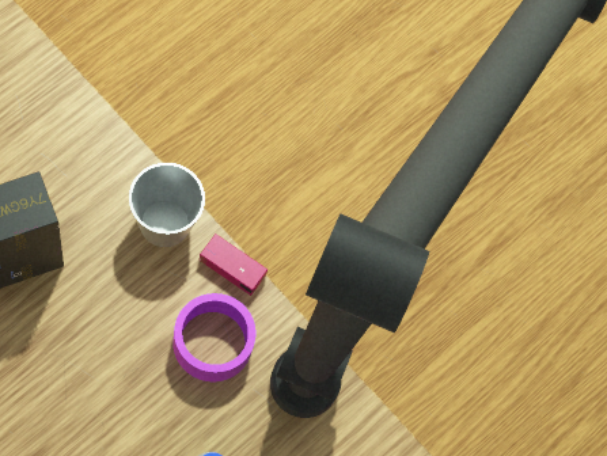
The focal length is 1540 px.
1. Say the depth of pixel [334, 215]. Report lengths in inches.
109.9 inches
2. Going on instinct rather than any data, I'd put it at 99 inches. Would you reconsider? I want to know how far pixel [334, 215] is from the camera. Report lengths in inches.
109.9 inches
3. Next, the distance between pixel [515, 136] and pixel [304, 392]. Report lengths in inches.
49.3 inches
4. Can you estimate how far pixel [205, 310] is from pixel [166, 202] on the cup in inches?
5.7 inches
